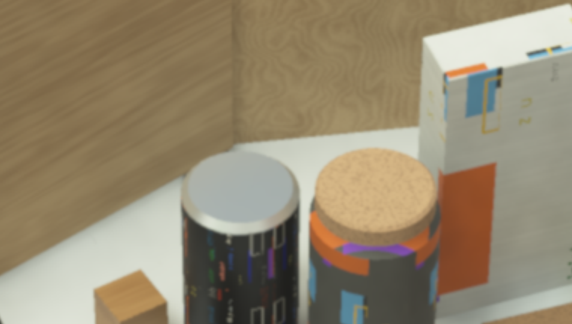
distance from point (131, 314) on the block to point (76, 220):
0.1 m
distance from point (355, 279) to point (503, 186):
0.12 m
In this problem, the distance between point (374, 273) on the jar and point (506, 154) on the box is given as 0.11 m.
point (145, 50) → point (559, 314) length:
0.28 m
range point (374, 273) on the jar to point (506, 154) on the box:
0.11 m
